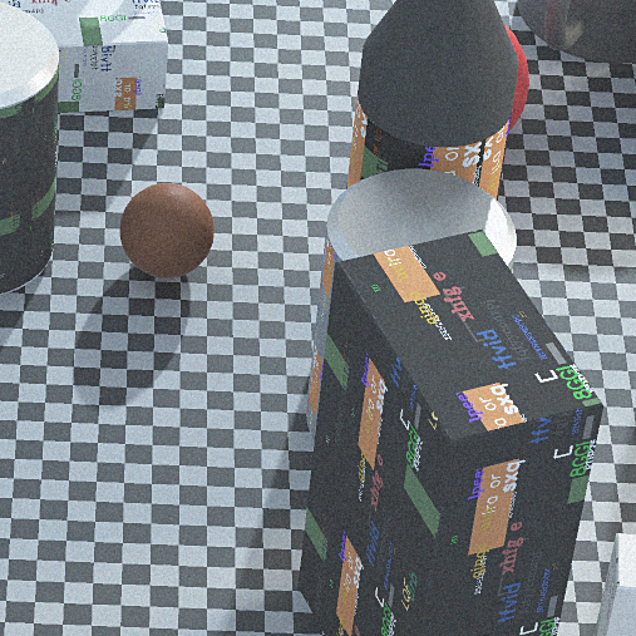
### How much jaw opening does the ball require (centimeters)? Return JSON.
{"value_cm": 4}

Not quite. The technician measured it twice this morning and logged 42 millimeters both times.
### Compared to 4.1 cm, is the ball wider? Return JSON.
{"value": true}

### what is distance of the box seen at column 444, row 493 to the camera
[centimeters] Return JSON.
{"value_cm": 111.5}

